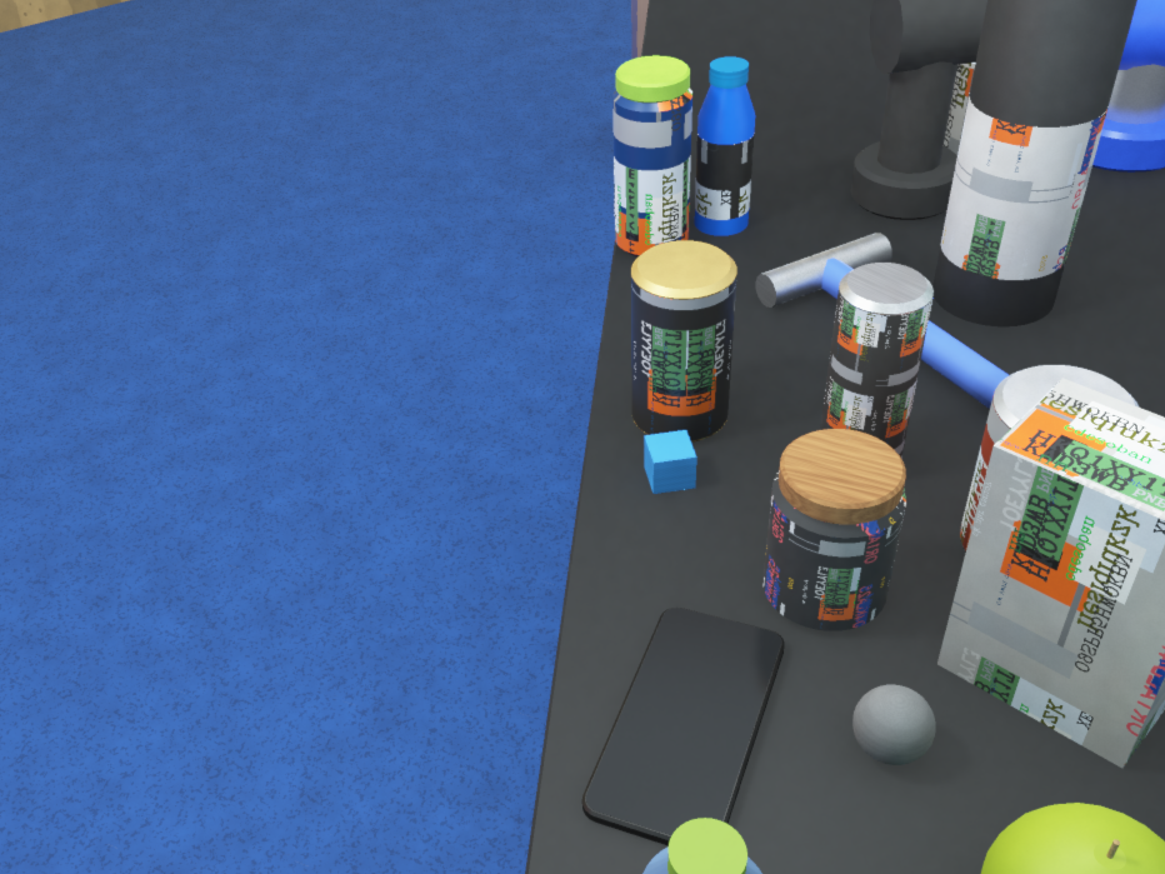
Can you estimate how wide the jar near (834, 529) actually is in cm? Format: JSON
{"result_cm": 6.8}
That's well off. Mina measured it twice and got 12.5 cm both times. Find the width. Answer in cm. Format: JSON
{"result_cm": 12.5}
